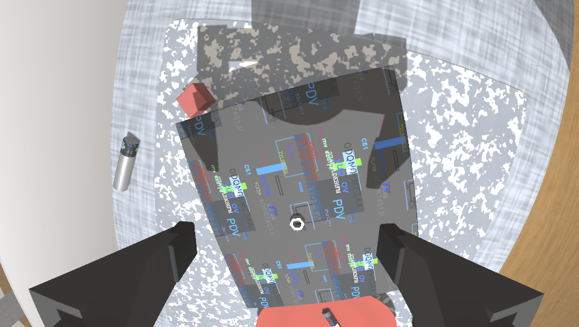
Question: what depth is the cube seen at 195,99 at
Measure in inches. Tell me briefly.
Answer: Somewhere near 9.6in.

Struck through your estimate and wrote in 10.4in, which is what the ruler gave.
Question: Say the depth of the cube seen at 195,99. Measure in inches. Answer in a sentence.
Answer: The depth is 10.4in.

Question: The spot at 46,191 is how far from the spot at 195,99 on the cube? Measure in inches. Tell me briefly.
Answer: 19.5in

